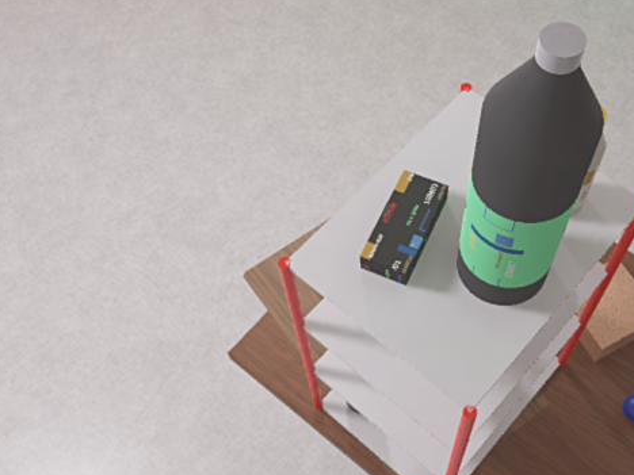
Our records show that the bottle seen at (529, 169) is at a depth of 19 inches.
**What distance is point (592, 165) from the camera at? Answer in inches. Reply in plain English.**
24.4 inches from the camera.

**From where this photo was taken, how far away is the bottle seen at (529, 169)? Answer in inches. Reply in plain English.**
It's 19 inches.

